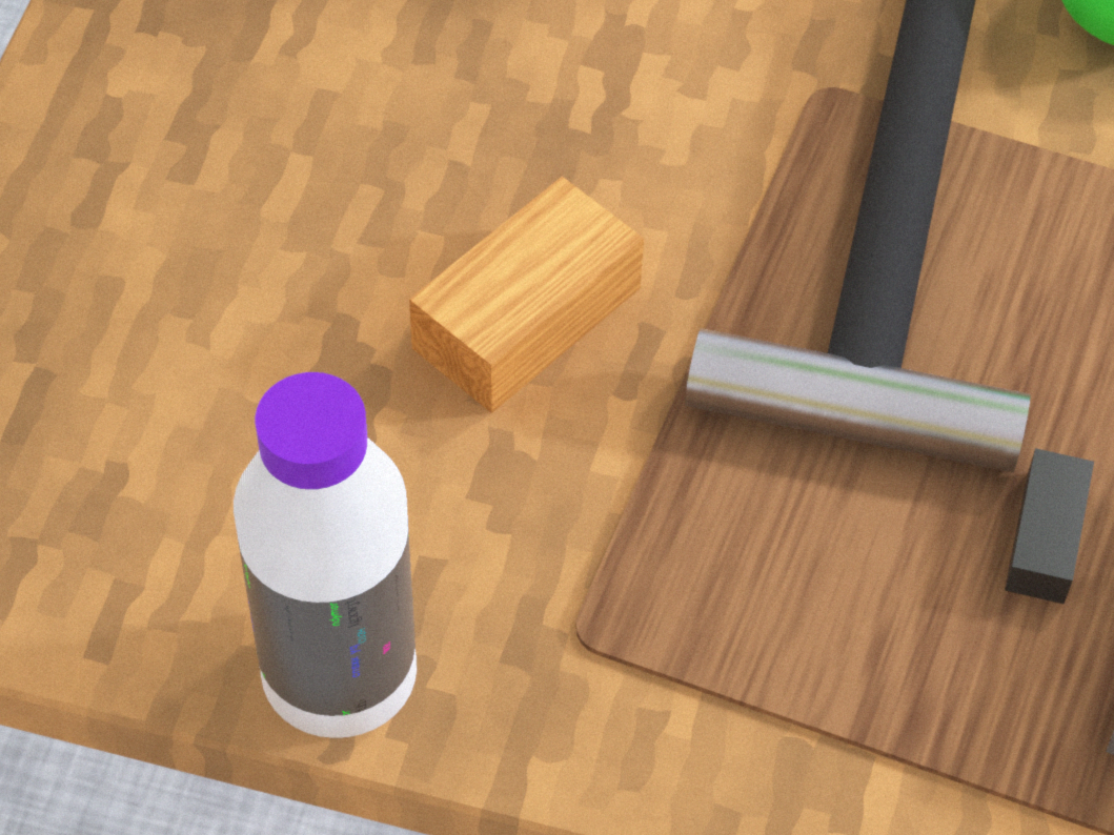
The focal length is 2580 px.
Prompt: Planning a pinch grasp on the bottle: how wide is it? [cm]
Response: 4.8

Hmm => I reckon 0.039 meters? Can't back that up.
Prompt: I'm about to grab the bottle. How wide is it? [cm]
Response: 4.8

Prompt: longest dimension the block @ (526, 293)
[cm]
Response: 8

